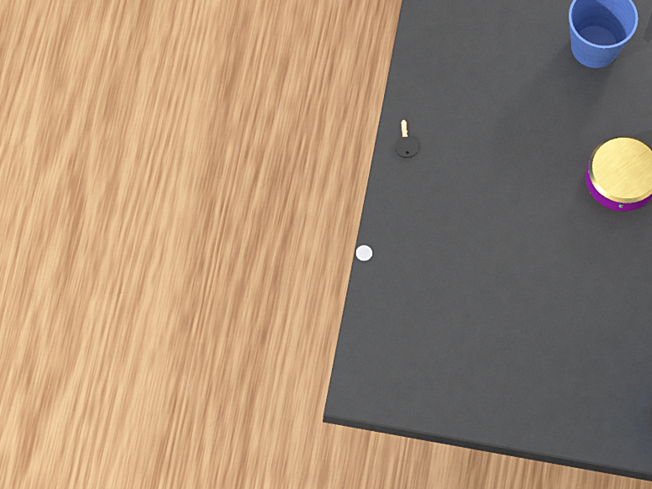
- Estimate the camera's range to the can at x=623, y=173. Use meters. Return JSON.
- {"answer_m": 2.65}
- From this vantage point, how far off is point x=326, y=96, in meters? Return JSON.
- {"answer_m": 3.49}
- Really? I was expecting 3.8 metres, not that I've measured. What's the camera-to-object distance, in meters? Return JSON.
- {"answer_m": 3.49}
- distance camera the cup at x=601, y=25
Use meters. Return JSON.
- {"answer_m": 2.75}
